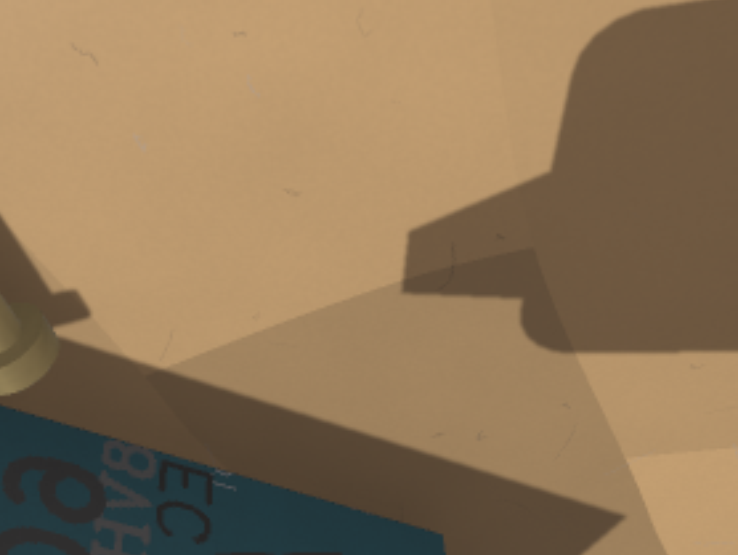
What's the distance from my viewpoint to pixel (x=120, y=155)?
5.1 inches.
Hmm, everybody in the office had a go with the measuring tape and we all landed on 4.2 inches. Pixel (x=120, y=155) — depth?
That's 4.2 inches.
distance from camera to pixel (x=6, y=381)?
4.4 inches from the camera.
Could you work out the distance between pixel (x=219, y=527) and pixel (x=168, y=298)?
1.2 inches
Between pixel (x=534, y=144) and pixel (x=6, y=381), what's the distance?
It comes to 2.2 inches.
